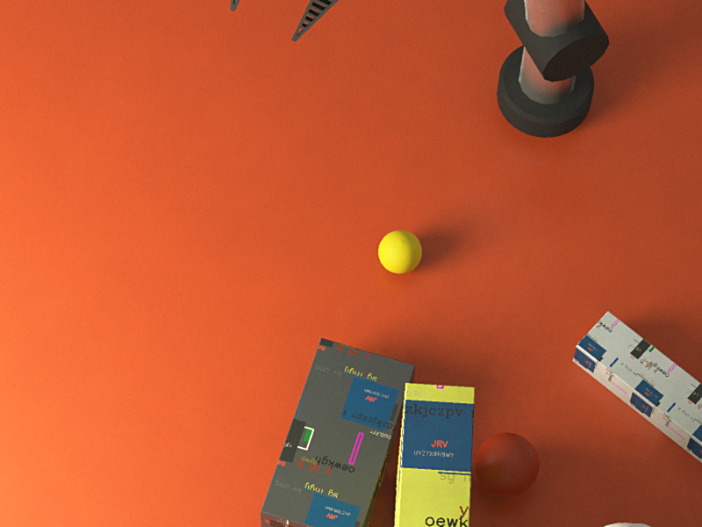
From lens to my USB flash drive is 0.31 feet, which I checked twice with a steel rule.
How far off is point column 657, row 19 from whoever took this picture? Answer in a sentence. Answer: The camera is separated from point column 657, row 19 by 8.1 feet.
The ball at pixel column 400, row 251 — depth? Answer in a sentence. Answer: The distance between the lens and the ball at pixel column 400, row 251 is 7.6 feet.
